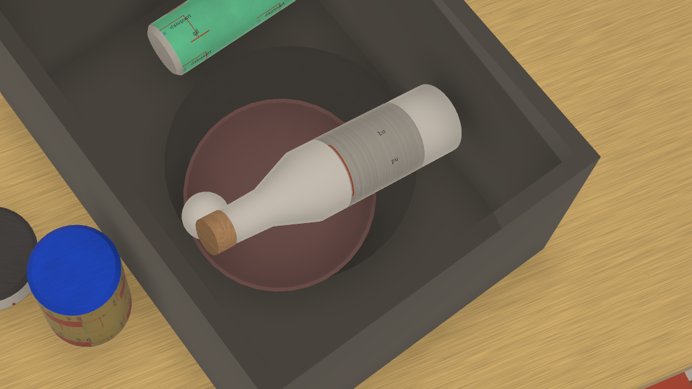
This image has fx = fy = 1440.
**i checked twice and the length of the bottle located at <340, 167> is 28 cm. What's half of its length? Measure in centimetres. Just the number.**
14

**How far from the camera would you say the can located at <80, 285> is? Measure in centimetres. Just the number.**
132.6

